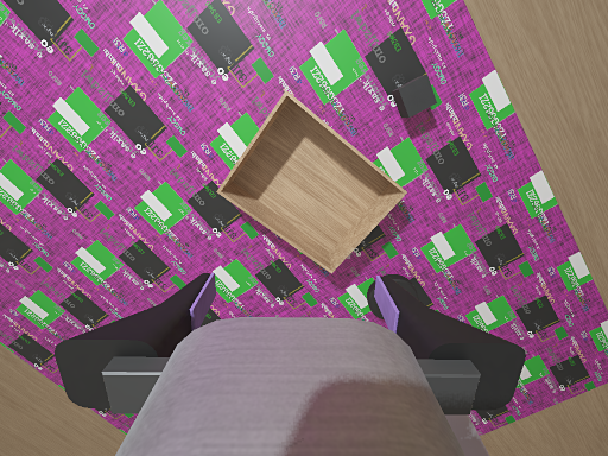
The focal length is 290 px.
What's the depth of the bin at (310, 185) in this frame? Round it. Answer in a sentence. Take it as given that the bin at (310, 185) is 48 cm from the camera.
The camera depth at the bin at (310, 185) is 48 cm.
